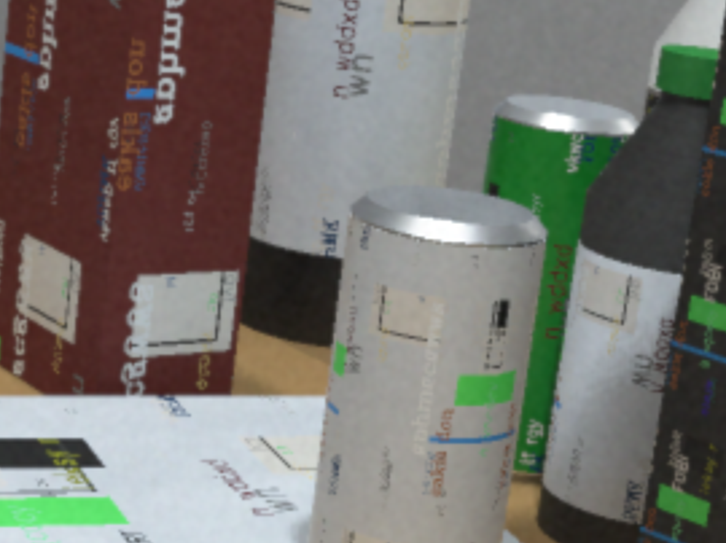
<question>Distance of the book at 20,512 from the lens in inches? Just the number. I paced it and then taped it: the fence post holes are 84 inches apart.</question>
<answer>25.3</answer>
